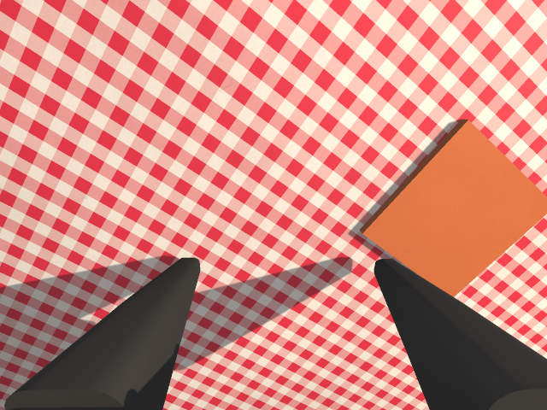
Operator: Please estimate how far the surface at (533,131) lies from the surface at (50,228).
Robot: The straight-line distance between the surface at (533,131) and the surface at (50,228) is 15.9 cm.
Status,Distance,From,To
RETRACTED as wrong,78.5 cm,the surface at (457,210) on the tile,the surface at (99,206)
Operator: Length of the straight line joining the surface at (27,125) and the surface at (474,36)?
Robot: Straight-line distance, the surface at (27,125) to the surface at (474,36): 13.1 cm.
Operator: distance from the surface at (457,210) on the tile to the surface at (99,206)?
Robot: From the surface at (457,210) on the tile to the surface at (99,206) it is 11.8 cm.
